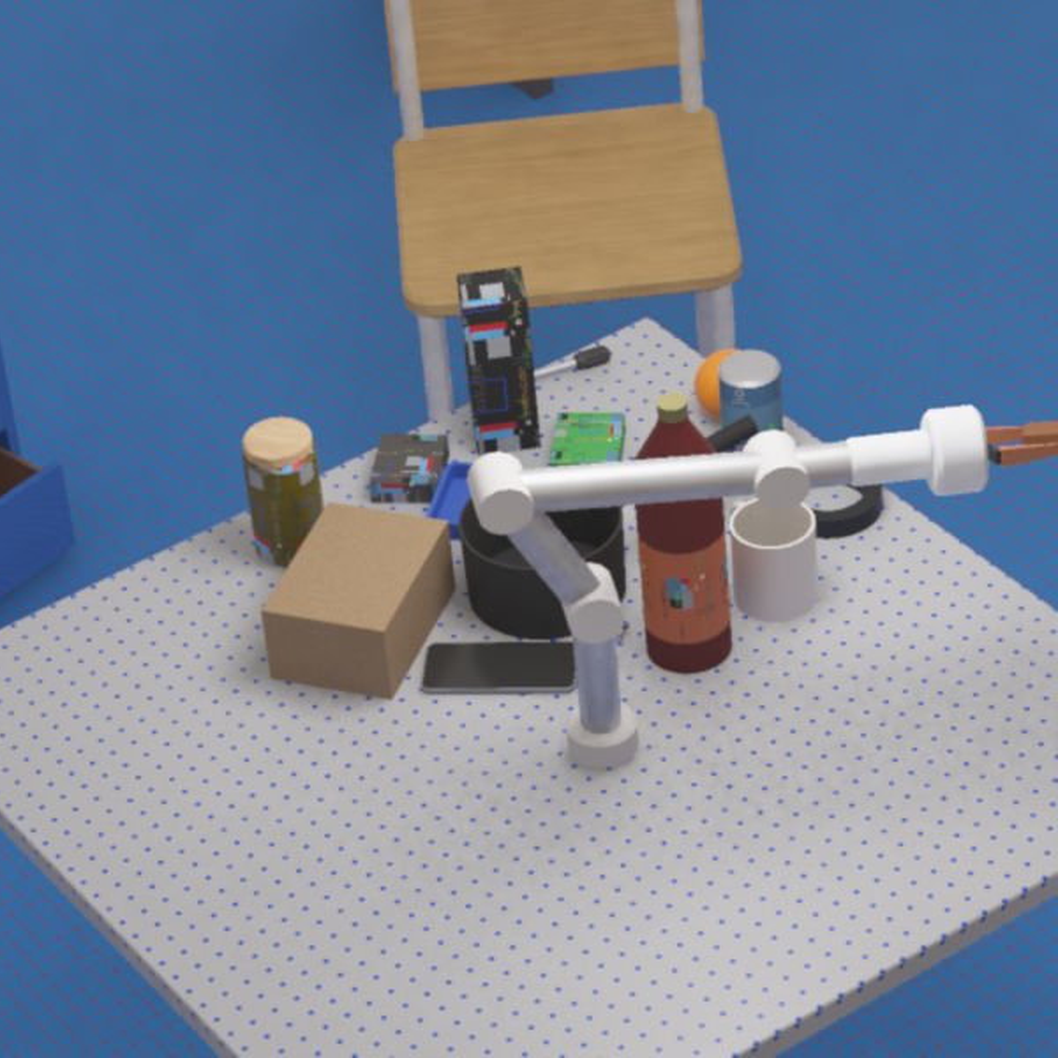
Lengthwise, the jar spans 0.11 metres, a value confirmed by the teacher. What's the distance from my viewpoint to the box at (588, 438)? 3.36 metres
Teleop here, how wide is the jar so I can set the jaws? 0.06 metres
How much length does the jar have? 0.11 metres
